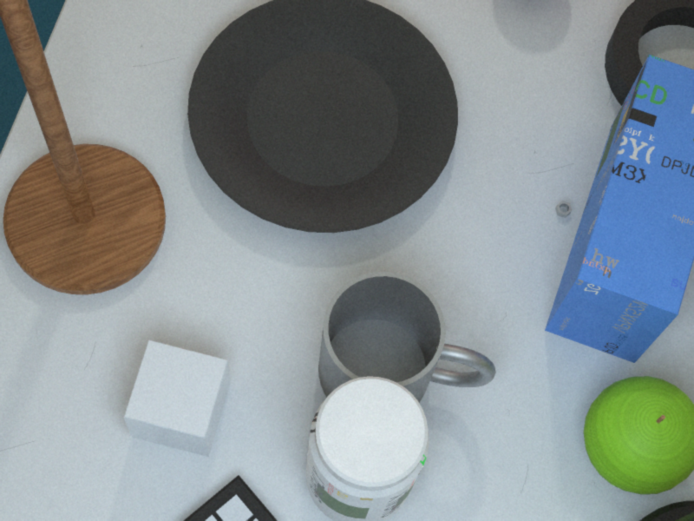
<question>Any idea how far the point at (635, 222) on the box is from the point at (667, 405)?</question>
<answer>About 11.2 centimetres.</answer>
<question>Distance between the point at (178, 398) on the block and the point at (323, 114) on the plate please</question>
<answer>About 24.1 centimetres.</answer>
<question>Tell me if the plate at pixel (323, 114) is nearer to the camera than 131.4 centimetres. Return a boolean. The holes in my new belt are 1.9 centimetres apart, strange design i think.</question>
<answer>True.</answer>
